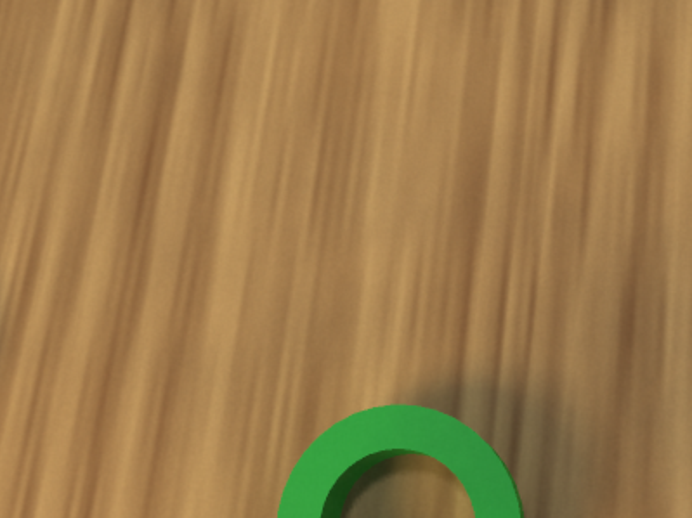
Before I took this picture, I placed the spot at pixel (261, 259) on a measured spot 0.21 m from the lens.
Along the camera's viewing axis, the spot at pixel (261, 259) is 0.21 m out.
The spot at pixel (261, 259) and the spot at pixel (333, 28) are 0.05 m apart.
